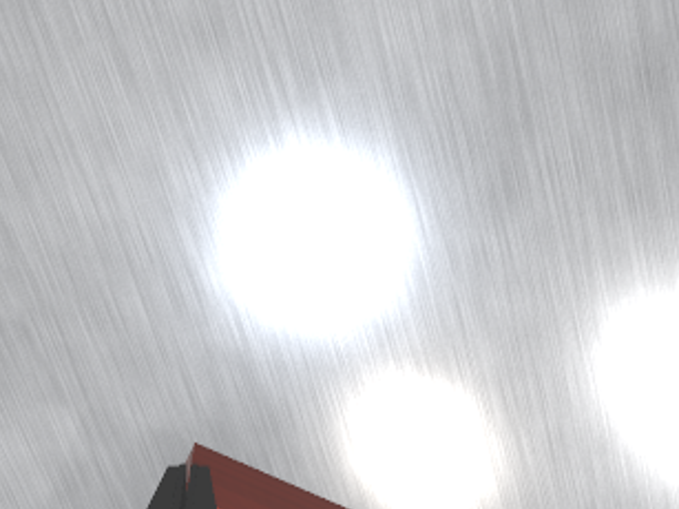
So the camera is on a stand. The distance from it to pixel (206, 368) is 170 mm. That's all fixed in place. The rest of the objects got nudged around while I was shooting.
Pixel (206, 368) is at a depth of 170 mm.
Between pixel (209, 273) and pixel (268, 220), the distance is 22 mm.
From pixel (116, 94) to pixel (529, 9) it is 104 mm.
